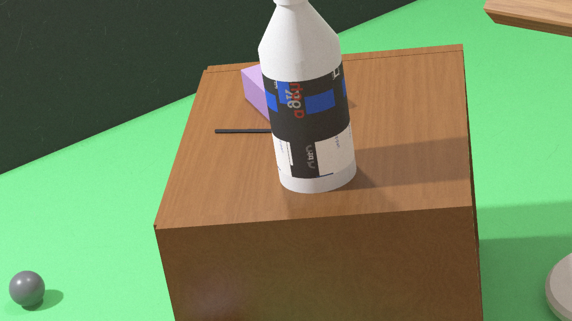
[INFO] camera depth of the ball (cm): 145
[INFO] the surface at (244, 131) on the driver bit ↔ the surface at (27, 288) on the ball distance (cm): 36
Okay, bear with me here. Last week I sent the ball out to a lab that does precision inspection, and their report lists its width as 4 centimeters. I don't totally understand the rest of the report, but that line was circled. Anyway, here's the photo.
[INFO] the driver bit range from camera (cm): 128
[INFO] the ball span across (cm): 4
